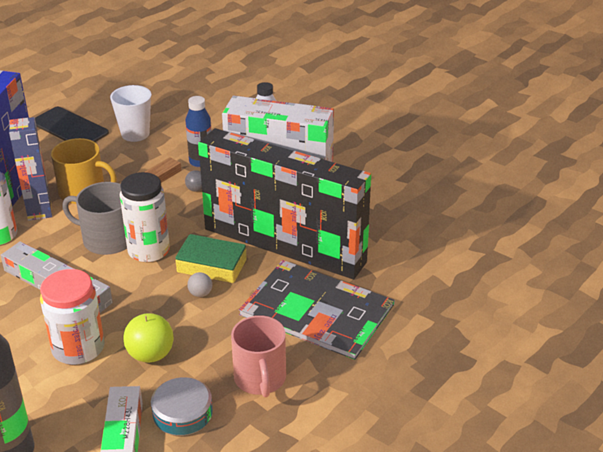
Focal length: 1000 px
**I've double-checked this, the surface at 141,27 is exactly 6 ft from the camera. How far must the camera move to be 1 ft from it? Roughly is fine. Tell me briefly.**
That comes to 5 ft.

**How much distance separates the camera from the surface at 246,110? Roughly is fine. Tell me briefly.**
The depth of the surface at 246,110 is 4 ft.

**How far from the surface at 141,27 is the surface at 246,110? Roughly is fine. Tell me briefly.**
Going straight from the surface at 246,110 to the surface at 141,27 covers 2 ft.

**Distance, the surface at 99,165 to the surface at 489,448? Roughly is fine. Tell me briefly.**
From the surface at 99,165 to the surface at 489,448 it is 2 ft.

